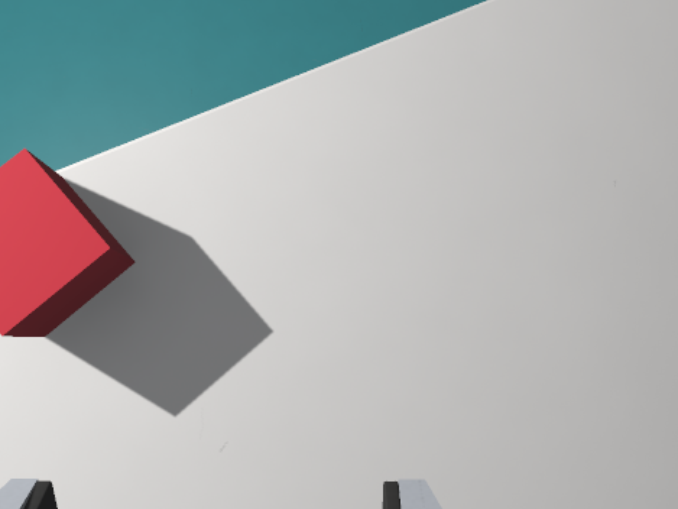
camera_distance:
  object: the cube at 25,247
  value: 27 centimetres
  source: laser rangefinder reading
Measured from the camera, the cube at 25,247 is 27 centimetres away.
